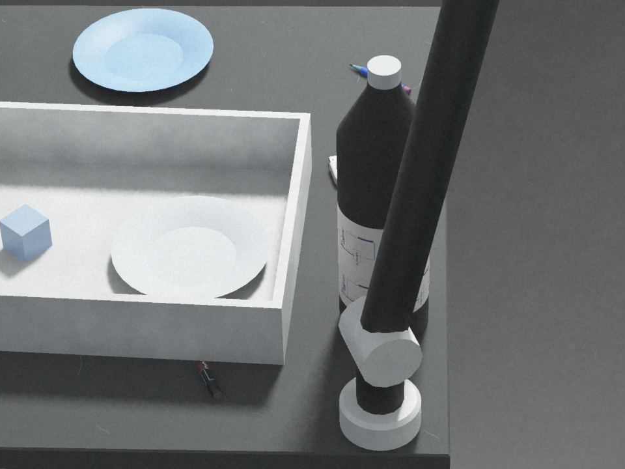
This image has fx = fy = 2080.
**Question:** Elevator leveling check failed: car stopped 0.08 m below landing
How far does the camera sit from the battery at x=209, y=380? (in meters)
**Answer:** 1.98 m

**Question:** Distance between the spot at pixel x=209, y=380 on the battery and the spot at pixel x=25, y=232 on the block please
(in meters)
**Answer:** 0.27 m

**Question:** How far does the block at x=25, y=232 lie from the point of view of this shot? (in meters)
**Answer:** 2.11 m

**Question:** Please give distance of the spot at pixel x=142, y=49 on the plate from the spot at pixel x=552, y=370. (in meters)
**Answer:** 0.92 m

